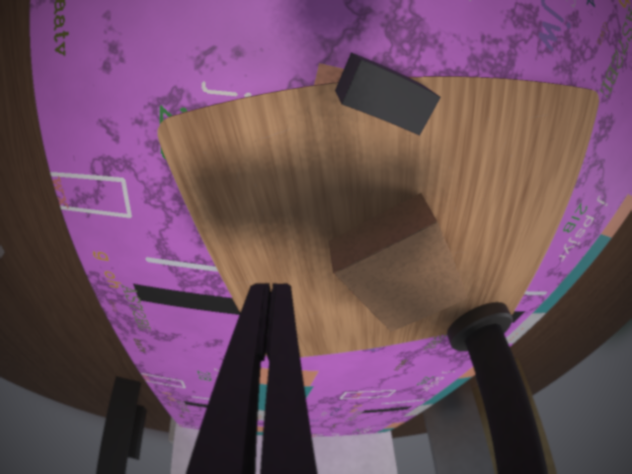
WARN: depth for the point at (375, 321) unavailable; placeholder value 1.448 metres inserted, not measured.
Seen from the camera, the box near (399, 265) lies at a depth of 0.21 metres.
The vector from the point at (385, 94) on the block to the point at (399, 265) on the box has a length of 0.12 metres.
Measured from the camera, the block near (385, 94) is 0.135 metres away.
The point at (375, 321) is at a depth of 0.321 metres.
